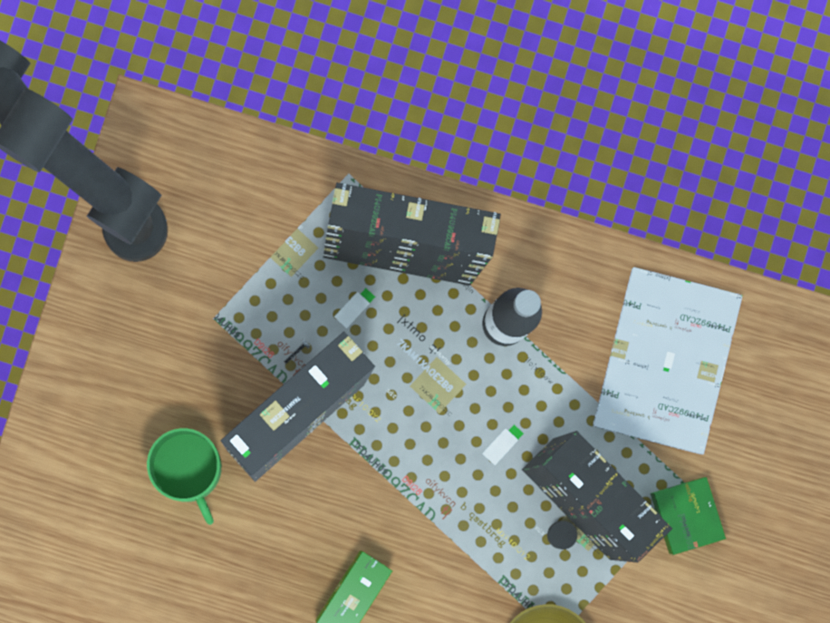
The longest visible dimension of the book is 0.7 ft.
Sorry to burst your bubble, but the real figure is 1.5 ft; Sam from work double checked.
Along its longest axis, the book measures 1.5 ft.
